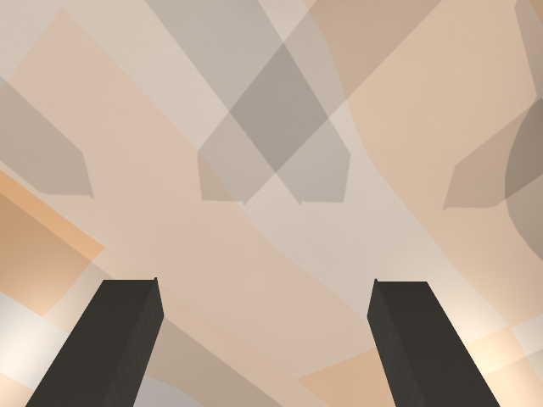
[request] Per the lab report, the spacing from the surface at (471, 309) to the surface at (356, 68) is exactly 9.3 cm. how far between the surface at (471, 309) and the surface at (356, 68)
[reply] 9.3 cm
